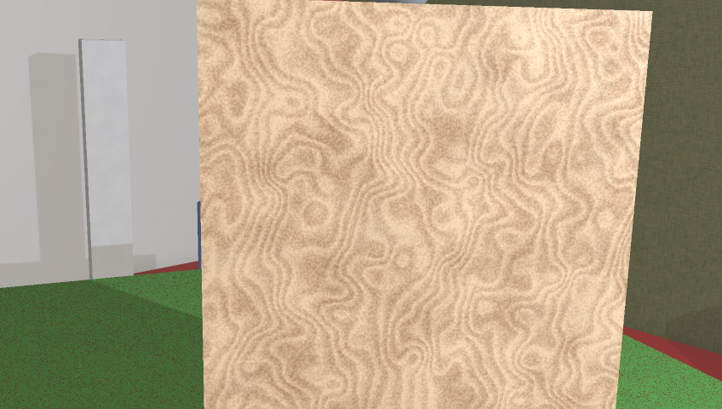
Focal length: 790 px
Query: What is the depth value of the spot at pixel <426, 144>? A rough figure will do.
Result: 55 cm.
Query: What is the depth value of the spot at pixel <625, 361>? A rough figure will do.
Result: 105 cm.
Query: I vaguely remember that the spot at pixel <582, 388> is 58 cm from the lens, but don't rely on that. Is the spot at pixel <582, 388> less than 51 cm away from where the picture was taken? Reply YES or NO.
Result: NO.
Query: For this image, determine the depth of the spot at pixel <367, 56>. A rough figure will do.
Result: 53 cm.
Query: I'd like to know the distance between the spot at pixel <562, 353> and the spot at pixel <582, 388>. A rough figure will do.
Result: 4 cm.
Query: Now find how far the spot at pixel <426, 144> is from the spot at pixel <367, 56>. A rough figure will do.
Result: 7 cm.
